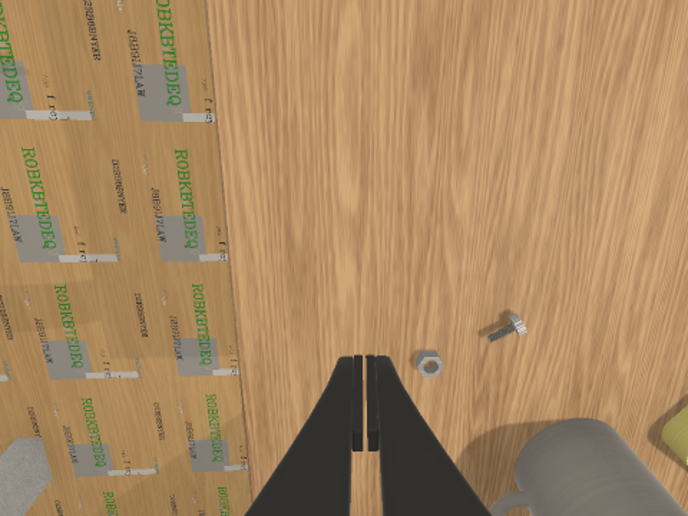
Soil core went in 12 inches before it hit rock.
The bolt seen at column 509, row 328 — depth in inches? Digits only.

11

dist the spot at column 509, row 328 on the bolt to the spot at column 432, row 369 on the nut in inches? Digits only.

2.3

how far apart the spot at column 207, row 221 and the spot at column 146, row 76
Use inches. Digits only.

14.9

